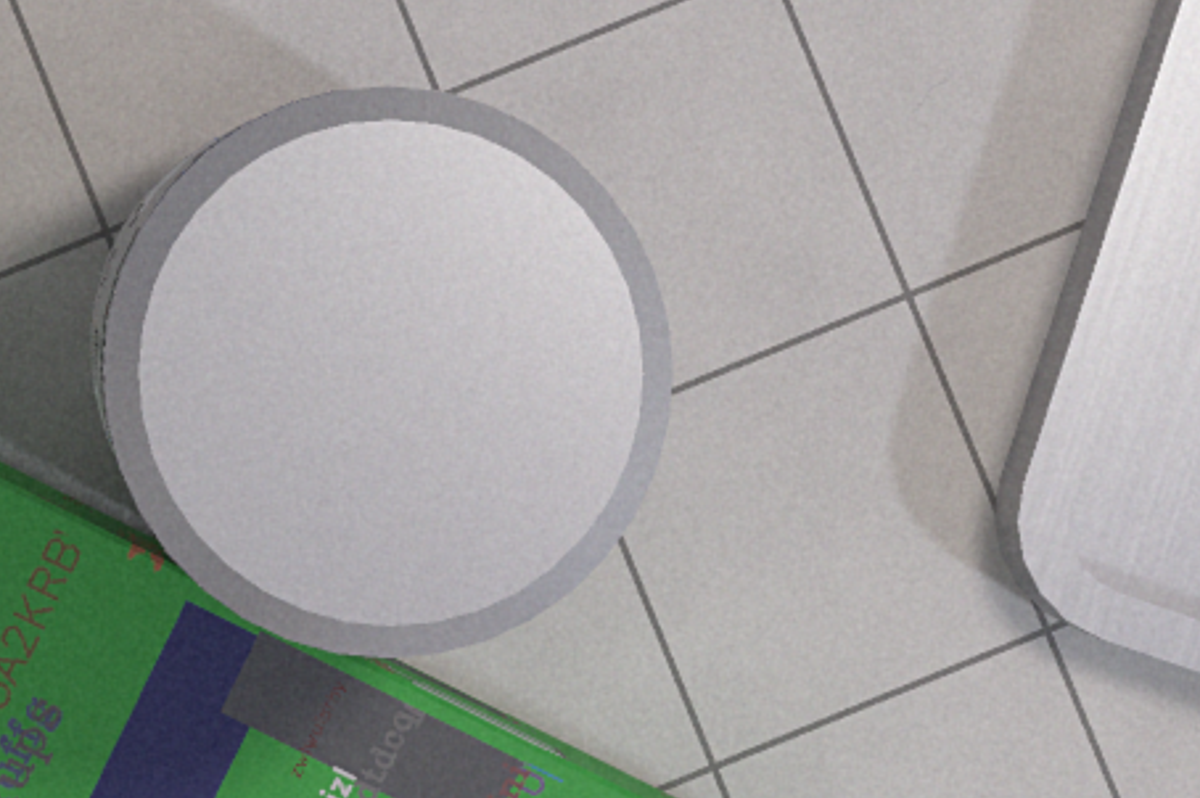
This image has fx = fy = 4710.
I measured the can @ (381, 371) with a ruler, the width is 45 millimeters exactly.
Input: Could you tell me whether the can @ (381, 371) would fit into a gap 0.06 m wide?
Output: yes
